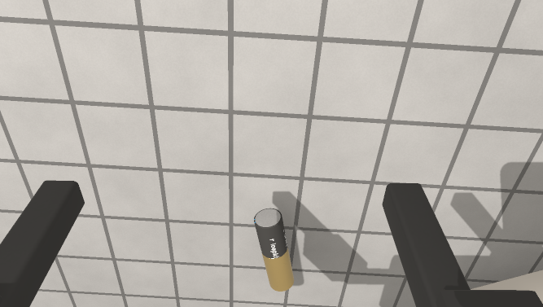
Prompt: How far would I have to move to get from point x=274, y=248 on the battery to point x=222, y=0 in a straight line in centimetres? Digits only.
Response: 15.3

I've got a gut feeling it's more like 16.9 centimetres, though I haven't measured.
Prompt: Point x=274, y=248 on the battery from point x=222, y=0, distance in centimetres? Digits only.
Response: 15.3

